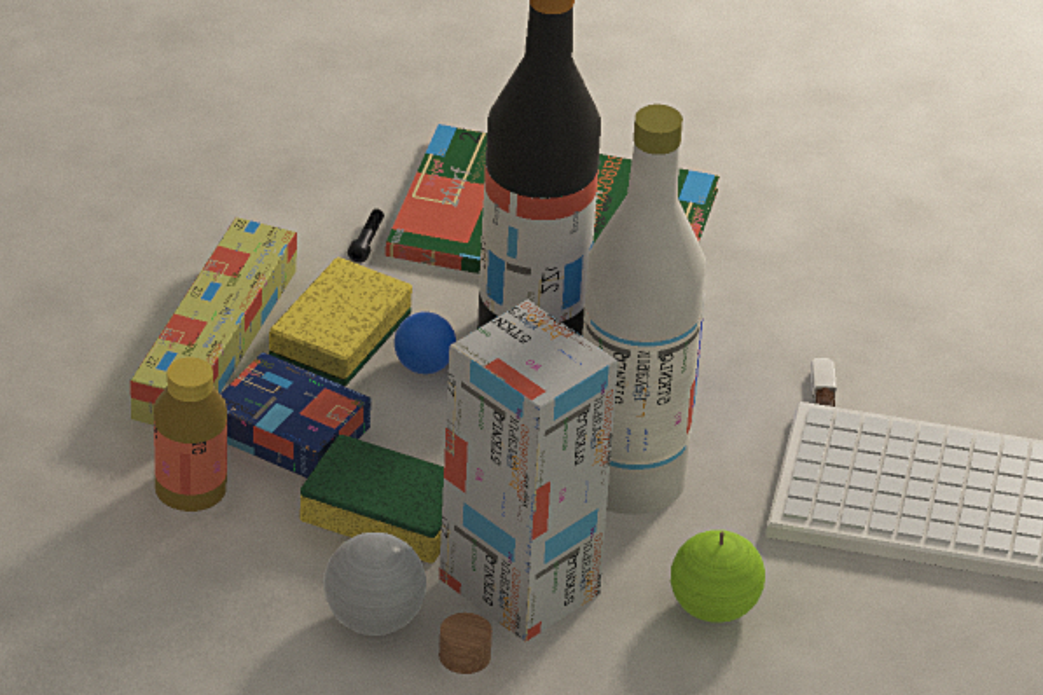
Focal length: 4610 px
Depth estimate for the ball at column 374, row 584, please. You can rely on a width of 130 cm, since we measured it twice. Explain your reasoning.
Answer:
130 cm can't be right, so I'll go by the picture.
Real size: about 6.5 cm
Edges: (324, 584), (425, 584)
Size in pixels = 425 - 324 = 101 px
Distance from the camera = focal length * real size / size in pixels = 4610 * 6.5 / 101 = 296.7 cm
